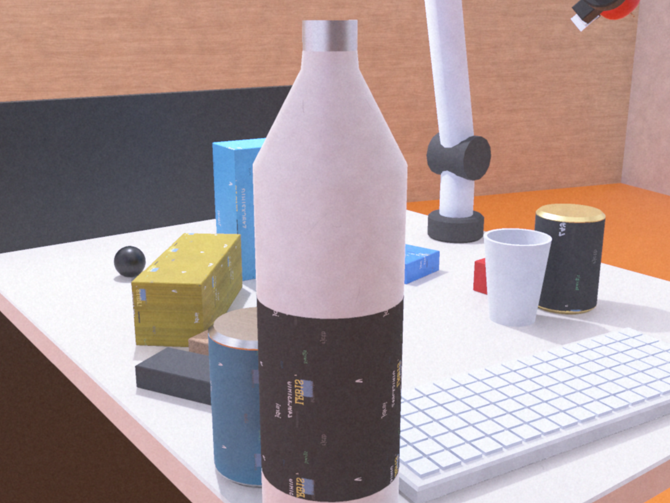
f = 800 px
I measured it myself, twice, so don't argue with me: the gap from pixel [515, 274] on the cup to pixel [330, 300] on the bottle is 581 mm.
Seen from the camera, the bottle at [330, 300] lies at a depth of 581 mm.
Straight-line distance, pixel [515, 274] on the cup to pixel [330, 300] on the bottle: 581 mm.
